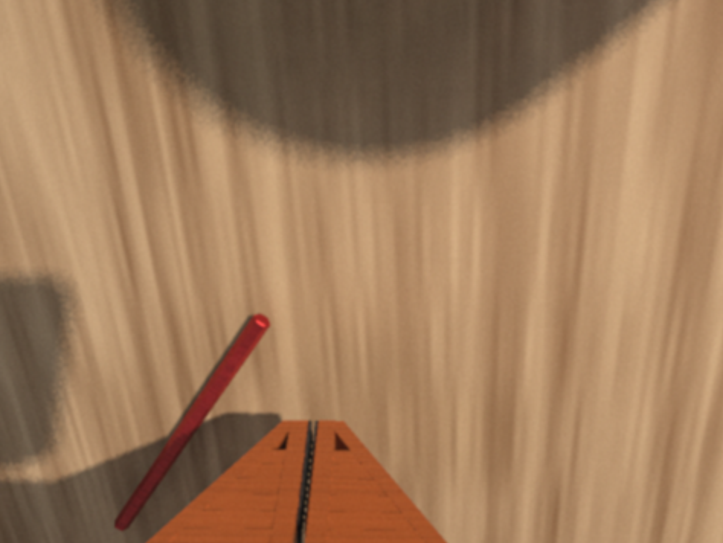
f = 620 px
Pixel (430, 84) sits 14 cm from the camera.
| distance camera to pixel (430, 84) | 14 cm. |
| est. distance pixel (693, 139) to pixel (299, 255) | 10 cm. |
